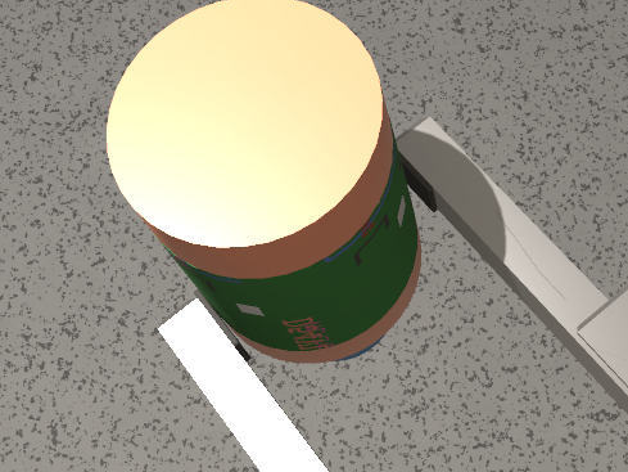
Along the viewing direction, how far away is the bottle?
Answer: Roughly 18.9 cm from the viewpoint.
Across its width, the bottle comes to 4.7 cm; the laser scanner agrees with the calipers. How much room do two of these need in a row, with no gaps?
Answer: That would be 9.4 cm.
